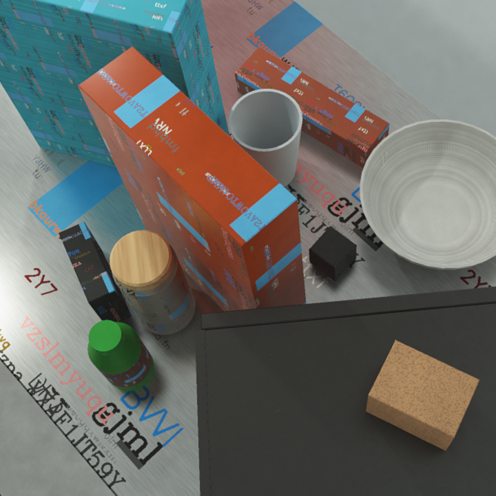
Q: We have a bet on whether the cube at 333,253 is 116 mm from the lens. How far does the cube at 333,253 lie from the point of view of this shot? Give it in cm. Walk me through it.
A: True size ≈ 4.2 cm
Edge pixels: (317, 240), (348, 266)
Size in pixels = sqrt((348 - 317)^2 + (266 - 240)^2) = 40 px
Focal length ≈ 830 px
Distance = focal length * true size / size in pixels = 830 * 4.2 / 40 = 87.2 cm
